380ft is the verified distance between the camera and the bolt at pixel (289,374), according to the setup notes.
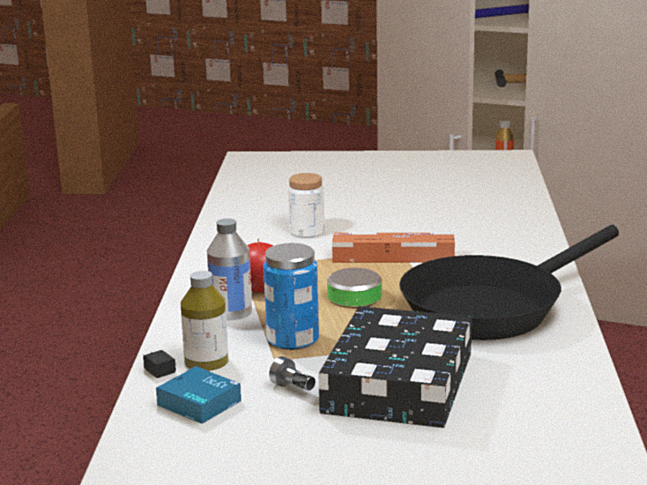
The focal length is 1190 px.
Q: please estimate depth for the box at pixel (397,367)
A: 4.9ft.
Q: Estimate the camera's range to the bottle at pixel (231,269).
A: 5.8ft.
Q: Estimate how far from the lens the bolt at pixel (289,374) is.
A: 380ft can't be right. It looks like about 5.1ft.
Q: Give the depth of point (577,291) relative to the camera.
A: 6.1ft.
